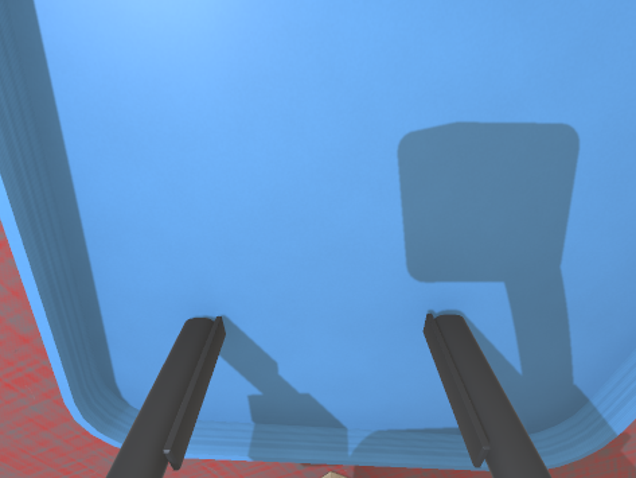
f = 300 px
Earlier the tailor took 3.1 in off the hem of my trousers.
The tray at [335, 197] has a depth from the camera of 3.4 in.
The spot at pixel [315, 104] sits 3 in from the camera.
